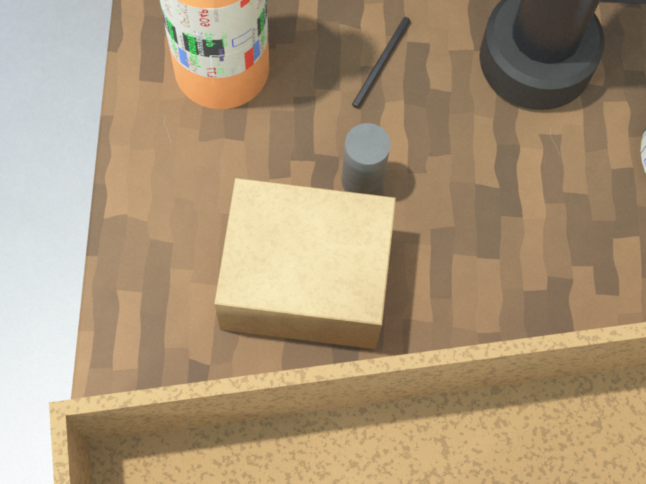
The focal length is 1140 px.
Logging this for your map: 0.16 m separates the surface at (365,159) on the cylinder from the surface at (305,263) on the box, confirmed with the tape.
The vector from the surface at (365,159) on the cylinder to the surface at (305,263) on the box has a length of 0.16 m.
